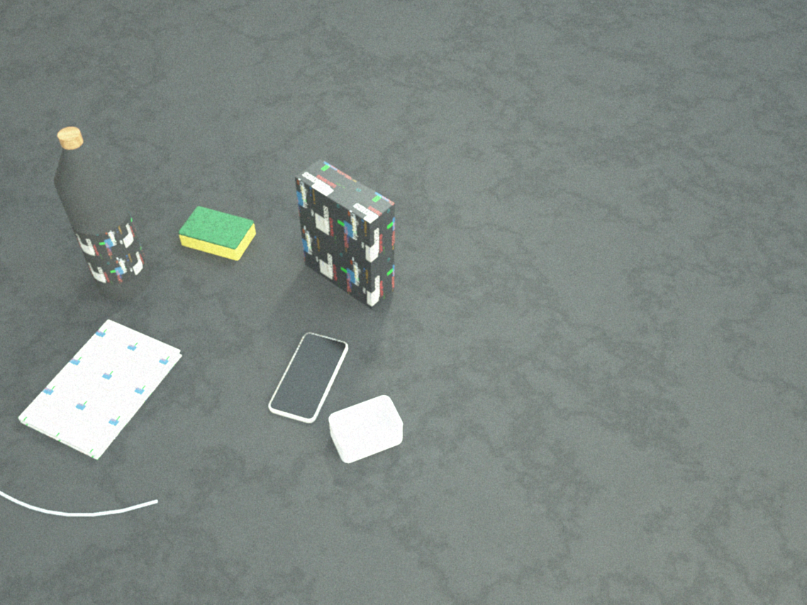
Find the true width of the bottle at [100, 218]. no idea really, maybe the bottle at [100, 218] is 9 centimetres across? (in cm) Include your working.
Distance ≈ 122.4 cm
Edge pixels: (70, 222), (126, 203)
Apparent size = √((126 − 70)² + (222 − 203)²) = 59 px
Focal length ≈ 810 px
Physical size = distance × apparent size ÷ focal length = 122.4 × 59 ÷ 810 = 8.9 cm
